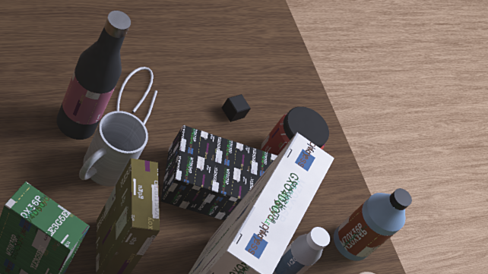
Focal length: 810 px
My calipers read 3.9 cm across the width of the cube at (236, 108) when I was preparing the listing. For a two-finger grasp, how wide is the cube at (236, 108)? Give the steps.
Actual size ≈ 3.9 cm, as given
No estimate is needed, so the answer is 3.9 cm.
